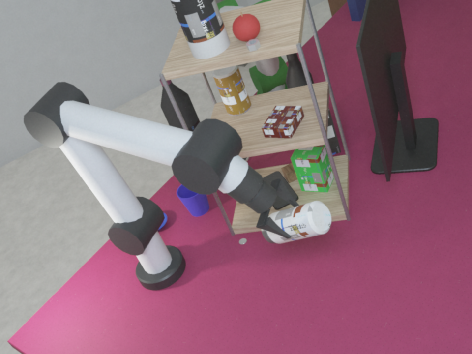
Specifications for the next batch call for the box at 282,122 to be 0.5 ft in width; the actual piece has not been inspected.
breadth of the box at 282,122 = 0.3 ft
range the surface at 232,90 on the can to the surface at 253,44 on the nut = 0.9 ft
